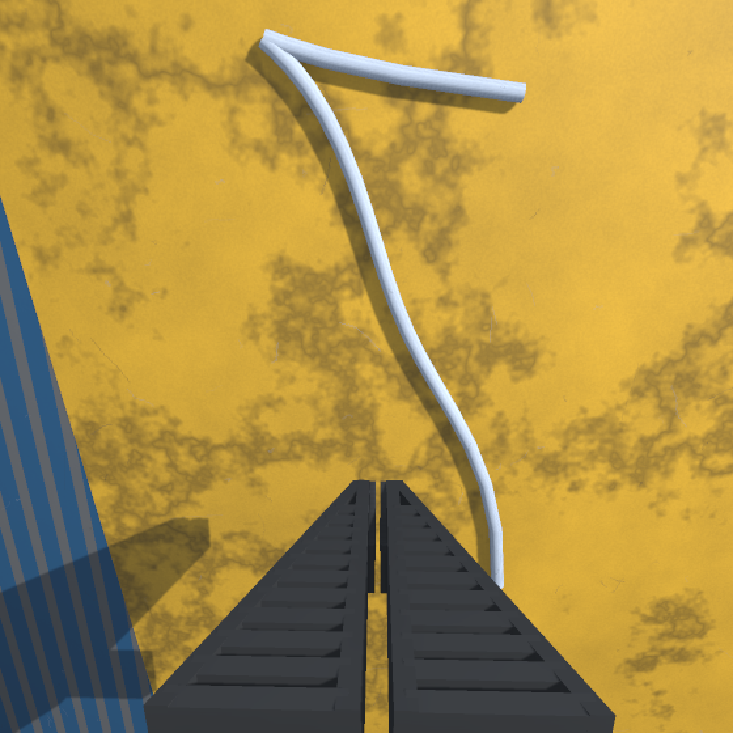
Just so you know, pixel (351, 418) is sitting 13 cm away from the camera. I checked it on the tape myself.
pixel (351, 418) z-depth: 13 cm
